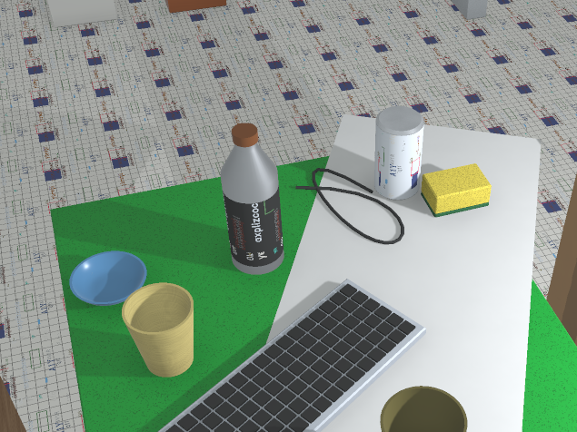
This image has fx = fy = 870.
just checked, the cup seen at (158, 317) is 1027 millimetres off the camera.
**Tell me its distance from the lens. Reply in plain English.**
Depth: 1027 millimetres.

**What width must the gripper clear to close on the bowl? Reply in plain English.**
92 millimetres wide.

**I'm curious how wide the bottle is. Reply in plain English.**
67 millimetres

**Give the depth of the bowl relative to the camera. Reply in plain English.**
Depth: 1120 millimetres.

